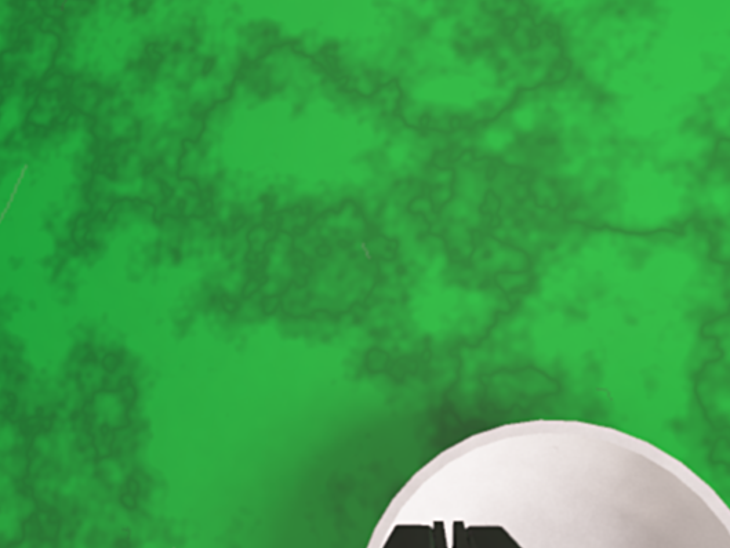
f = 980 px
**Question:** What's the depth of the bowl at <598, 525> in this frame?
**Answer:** 240 millimetres

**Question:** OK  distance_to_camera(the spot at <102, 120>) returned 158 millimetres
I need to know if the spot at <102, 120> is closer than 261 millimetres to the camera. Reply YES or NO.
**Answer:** YES

